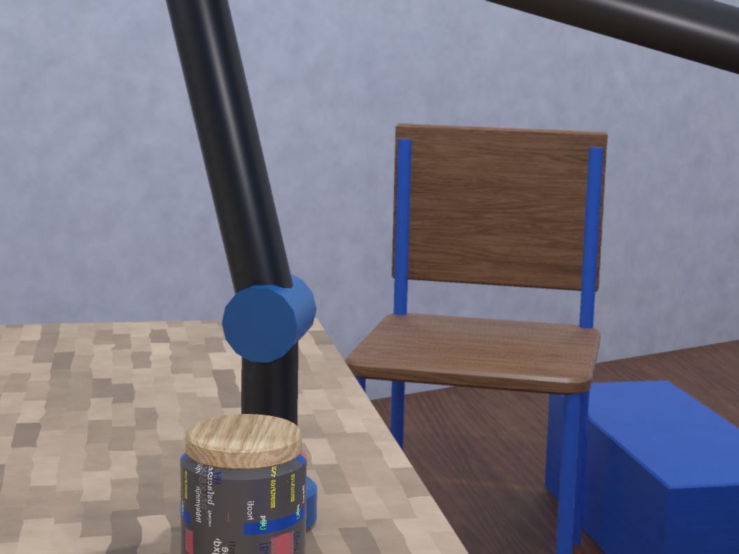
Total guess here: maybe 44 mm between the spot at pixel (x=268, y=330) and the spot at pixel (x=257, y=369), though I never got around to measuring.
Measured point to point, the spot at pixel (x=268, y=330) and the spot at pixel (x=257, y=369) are 39 mm apart.
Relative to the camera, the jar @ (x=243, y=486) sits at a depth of 869 mm.
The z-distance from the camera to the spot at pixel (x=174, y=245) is 3235 mm.
